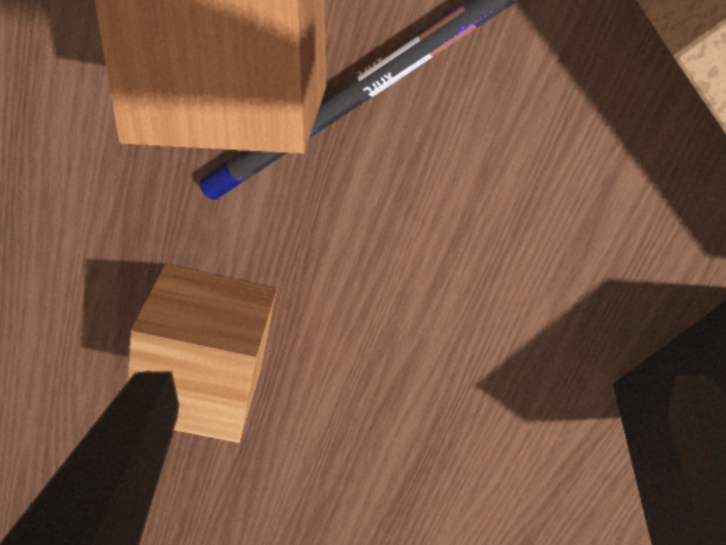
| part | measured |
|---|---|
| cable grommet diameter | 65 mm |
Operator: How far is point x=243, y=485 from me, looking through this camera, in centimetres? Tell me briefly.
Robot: Point x=243, y=485 is at a depth of 37.8 centimetres.
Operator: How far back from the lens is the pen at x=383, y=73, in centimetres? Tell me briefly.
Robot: The distance from the camera to the pen at x=383, y=73 is 25.8 centimetres.
